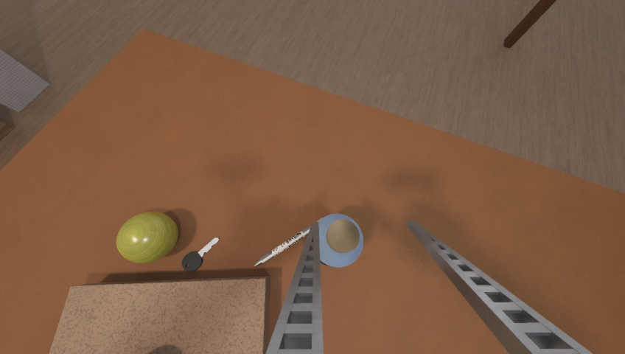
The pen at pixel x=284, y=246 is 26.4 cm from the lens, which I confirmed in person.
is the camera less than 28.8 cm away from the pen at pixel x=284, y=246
Yes
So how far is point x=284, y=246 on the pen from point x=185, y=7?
About 181.1 cm
